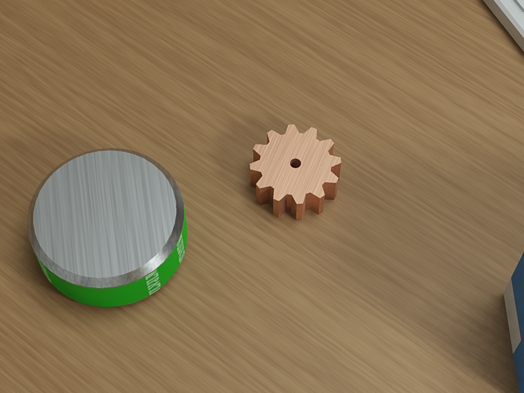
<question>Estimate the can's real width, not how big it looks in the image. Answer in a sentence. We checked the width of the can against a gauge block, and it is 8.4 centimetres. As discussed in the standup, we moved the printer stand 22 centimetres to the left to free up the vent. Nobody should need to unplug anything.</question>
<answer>The true width of the can is 8.4 centimetres.</answer>
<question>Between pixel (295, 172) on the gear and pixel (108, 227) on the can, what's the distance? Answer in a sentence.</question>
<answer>From pixel (295, 172) on the gear to pixel (108, 227) on the can it is 11 centimetres.</answer>
